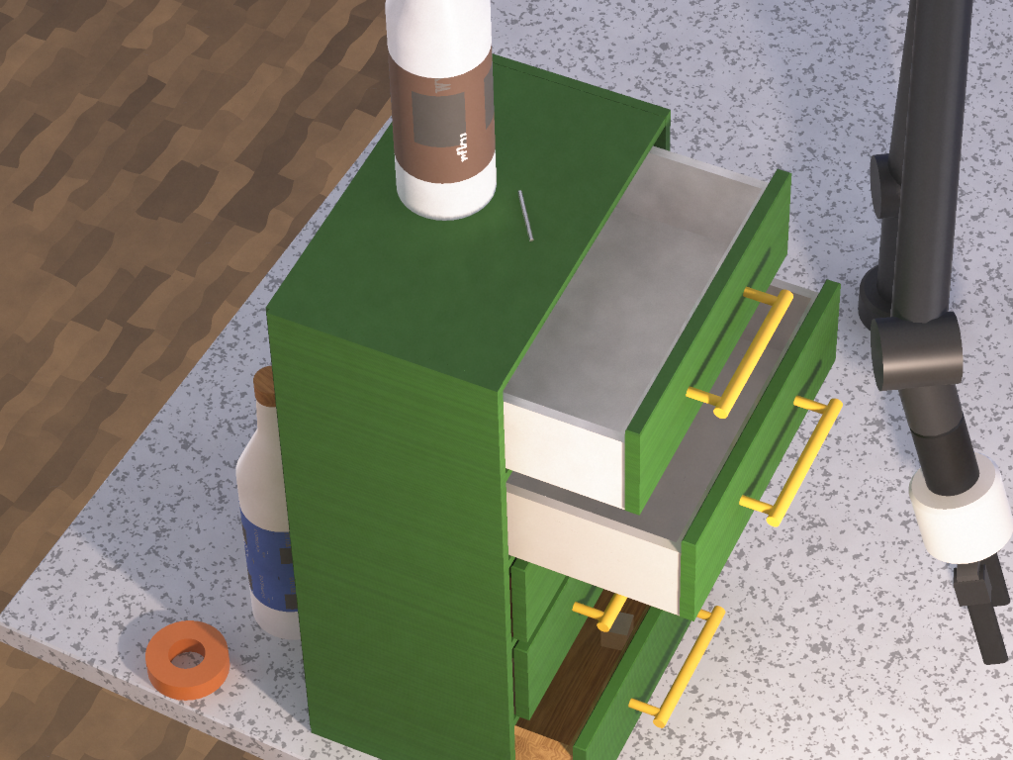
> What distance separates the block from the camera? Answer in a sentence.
That's 3.14 m.
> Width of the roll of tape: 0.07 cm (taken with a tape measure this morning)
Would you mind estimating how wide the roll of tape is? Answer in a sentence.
It looks closer to 0.07 m, so I'd double-check that 0.07 cm.
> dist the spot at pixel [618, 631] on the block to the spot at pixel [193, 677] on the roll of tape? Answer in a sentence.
They're about 0.36 m apart.
